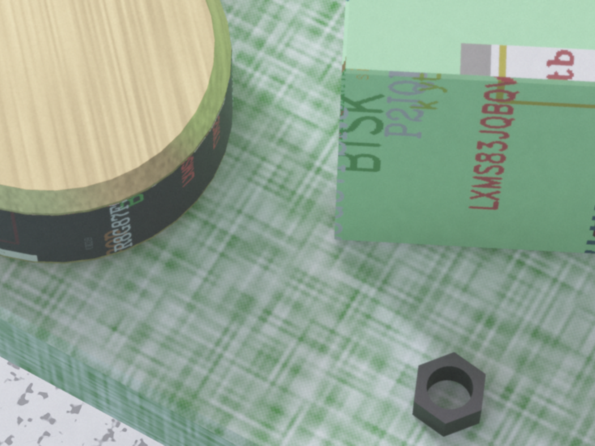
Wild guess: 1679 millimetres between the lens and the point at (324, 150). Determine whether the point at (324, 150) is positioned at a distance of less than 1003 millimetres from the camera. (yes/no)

Yes

